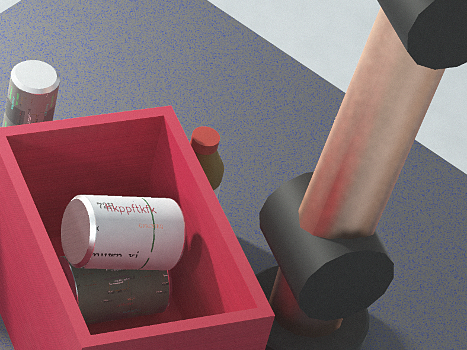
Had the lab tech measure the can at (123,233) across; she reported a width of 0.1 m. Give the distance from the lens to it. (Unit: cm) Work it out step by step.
Actual size ≈ 10.0 cm (as stated)
Endpoints: (122, 269), (125, 197)
Size in pixels = √((125 - 122)² + (269 - 197)²) = 72 px
Focal length ≈ 2420 px
Depth = focal length × actual size / size in pixels = 2420 × 10.0 / 72 = 336.1 cm
